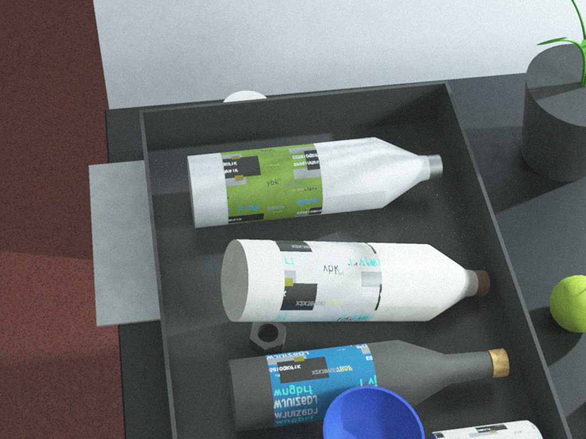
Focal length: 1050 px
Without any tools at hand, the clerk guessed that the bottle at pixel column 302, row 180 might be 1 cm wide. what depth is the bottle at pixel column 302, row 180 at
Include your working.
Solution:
Actual span ≈ 8.6 cm
Opposite edges: (312, 143), (319, 214)
Span in pixels = √((319 - 312)² + (214 - 143)²) = 71 px
Distance from the camera = focal length × actual span / span in pixels = 1050 × 8.6 / 71 = 127.2 cm
